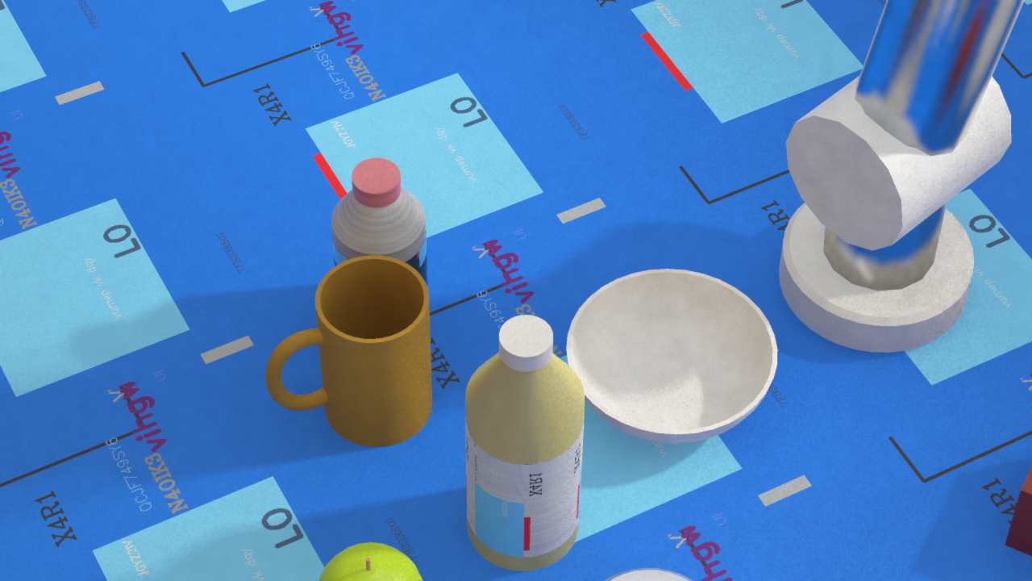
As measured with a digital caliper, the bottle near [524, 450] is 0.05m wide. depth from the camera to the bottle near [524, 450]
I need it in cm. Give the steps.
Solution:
Real span ≈ 5.0 cm (from the question)
Edge pixels: (466, 443), (582, 443)
Apparent span = 582 - 466 = 116 px
Focal length ≈ 2420 px
Distance = focal length × real span / apparent span = 2420 × 5.0 / 116 = 104.3 cm
